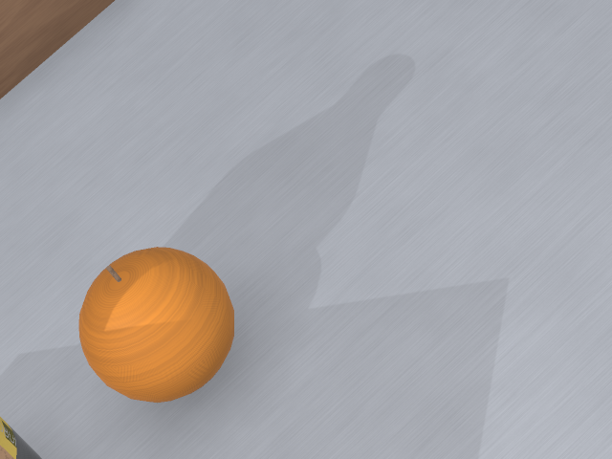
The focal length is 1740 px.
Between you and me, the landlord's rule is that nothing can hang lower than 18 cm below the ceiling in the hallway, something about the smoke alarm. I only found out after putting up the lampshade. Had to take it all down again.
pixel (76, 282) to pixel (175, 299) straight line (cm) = 17
